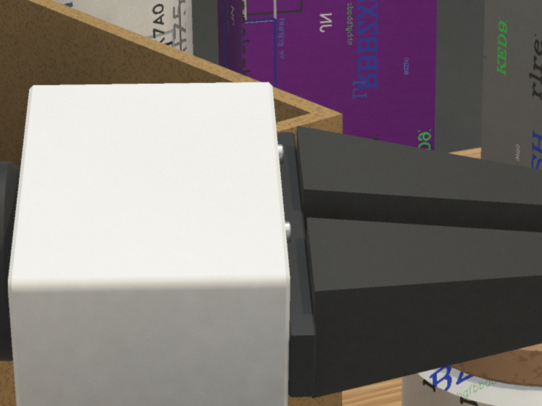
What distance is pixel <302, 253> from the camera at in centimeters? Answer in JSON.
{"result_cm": 47.2}
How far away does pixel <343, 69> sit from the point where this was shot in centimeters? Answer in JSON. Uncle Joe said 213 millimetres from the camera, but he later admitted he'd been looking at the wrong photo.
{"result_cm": 96}
